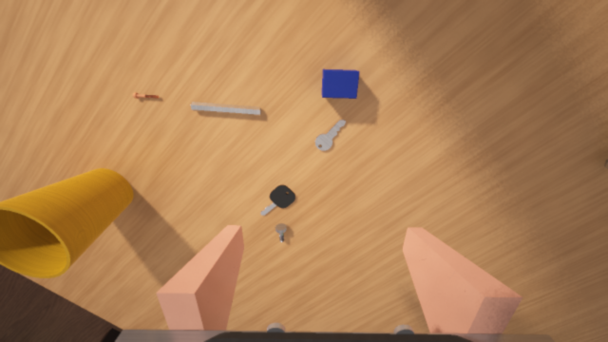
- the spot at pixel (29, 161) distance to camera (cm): 28.7
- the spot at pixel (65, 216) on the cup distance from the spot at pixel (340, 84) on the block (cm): 27
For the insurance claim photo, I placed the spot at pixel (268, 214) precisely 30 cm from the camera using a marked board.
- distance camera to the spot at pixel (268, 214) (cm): 30
